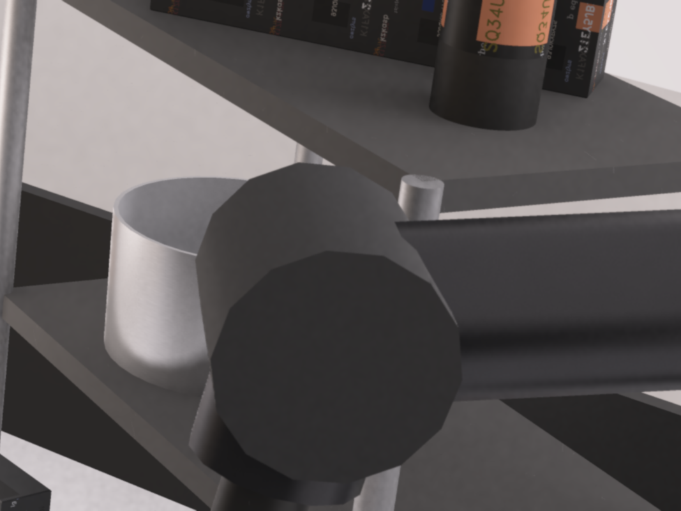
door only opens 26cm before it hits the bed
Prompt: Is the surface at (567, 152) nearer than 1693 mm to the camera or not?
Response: yes

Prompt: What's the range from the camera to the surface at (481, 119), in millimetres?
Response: about 1150 mm

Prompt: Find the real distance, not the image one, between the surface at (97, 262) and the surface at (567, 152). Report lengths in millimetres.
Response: about 1059 mm

